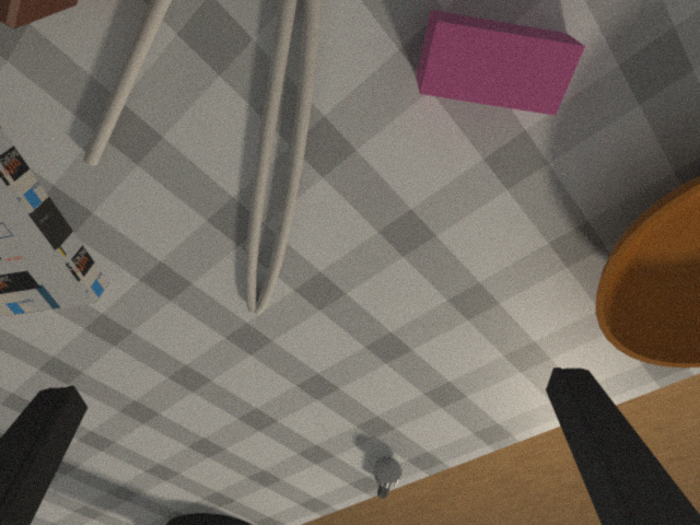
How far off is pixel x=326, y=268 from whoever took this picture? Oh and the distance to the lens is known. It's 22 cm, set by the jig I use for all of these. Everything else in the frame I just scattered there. 22 cm
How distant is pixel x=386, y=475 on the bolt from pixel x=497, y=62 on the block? 26 cm
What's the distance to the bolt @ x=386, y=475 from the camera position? 31 cm
